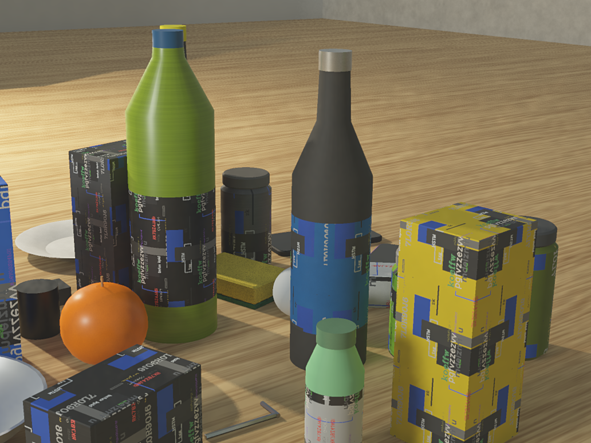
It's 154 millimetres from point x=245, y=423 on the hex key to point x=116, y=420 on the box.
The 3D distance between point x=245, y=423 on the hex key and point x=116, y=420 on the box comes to 154 millimetres.
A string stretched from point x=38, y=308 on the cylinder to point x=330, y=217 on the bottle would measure 324 millimetres.
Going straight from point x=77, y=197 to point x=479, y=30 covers 3767 millimetres.
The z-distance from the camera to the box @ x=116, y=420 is 635 millimetres.
